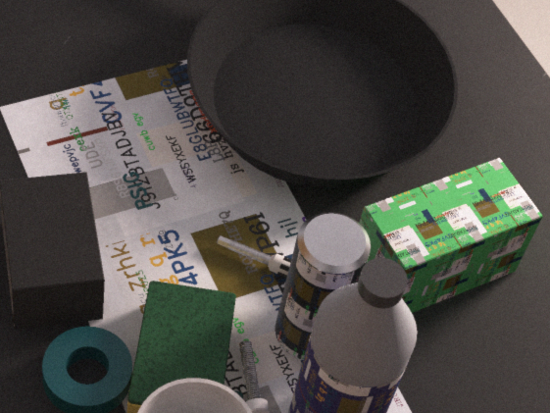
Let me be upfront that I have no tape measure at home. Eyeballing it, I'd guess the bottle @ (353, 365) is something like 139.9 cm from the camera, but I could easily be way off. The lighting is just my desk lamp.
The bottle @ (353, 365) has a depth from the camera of 87.4 cm.
